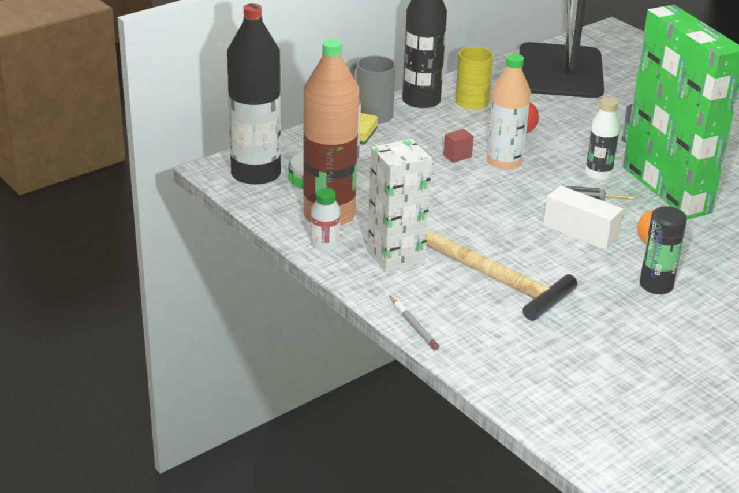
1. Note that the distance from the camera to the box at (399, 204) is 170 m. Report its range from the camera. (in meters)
I think there's been a mix-up: it looks like 1.99 m, not 170 m.
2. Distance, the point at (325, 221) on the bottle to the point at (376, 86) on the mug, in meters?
0.44 m
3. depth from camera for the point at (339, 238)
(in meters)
2.11 m
